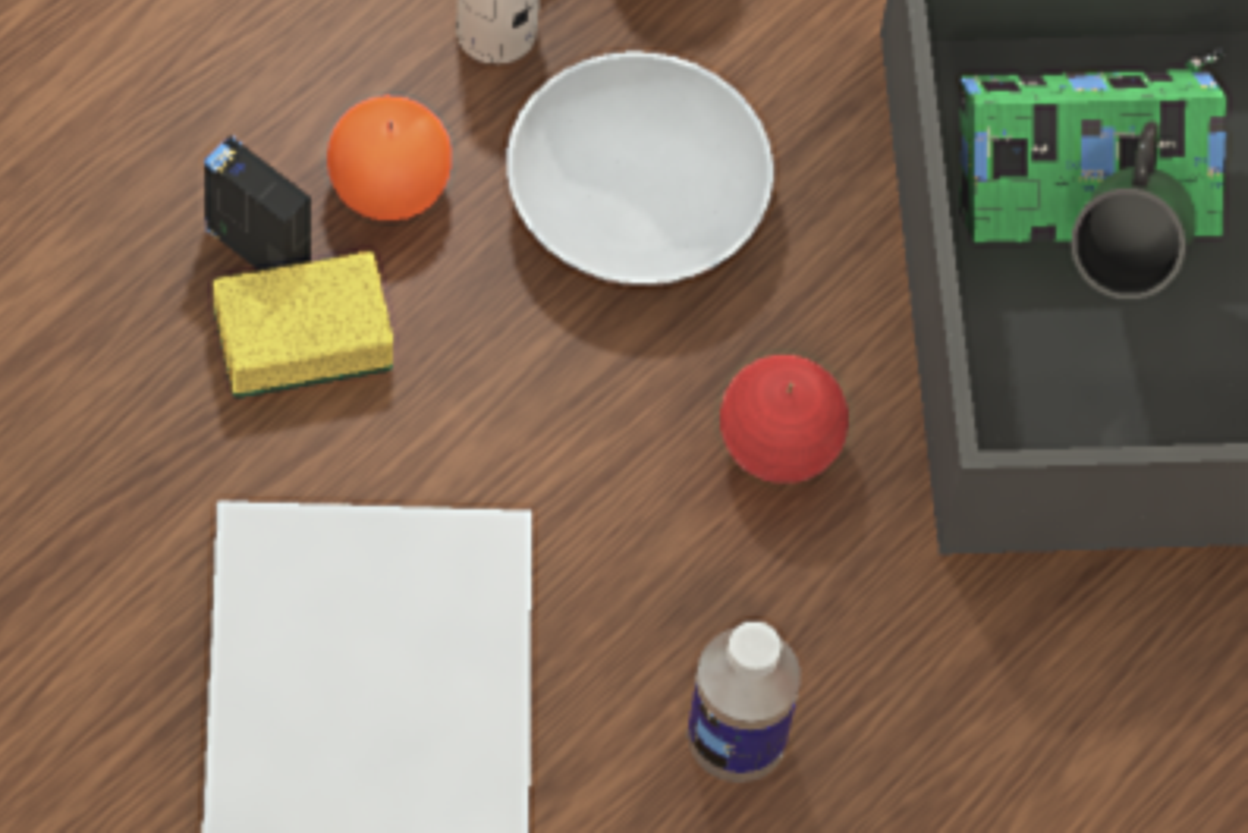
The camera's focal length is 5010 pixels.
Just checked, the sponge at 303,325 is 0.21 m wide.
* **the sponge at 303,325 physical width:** 0.21 m
